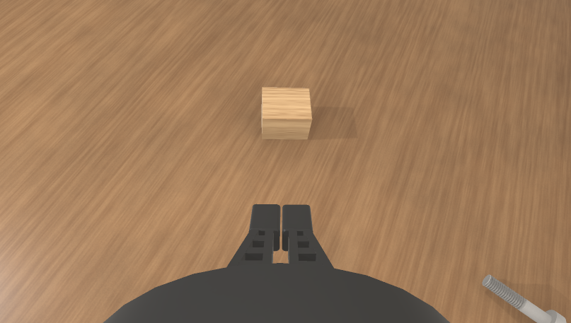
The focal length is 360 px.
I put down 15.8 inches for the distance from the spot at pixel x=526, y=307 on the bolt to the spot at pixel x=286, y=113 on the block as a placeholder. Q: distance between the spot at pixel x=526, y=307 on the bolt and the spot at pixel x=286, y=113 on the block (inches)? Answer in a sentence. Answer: It's about 7.2 inches.
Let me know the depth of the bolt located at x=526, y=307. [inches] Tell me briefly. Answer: Around 8 inches.
